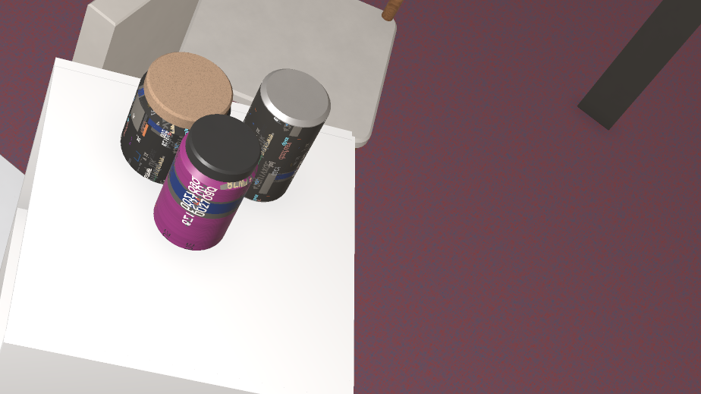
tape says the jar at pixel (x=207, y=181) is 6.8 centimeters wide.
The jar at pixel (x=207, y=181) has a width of 6.8 centimeters.
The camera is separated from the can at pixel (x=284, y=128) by 109.8 centimeters.
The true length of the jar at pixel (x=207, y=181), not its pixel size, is 13 centimeters.
